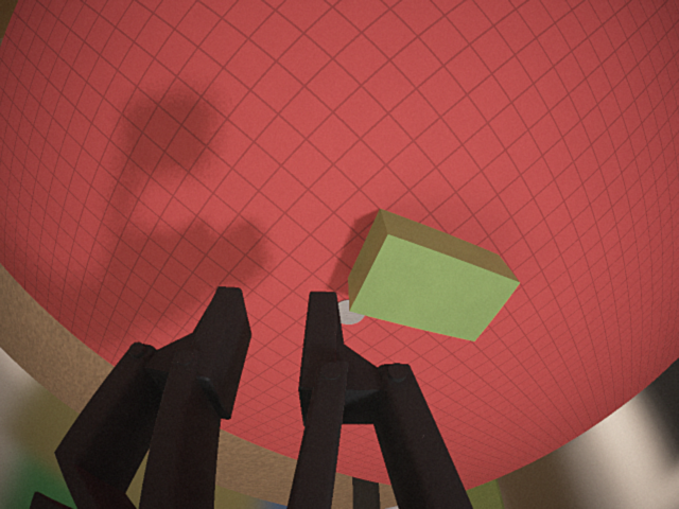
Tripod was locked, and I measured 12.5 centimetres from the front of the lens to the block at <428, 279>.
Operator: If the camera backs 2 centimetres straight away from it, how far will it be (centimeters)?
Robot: 14.5 centimetres.
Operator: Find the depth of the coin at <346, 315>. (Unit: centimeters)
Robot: 16.8 centimetres.
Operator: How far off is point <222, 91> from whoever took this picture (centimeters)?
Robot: 10.8 centimetres.
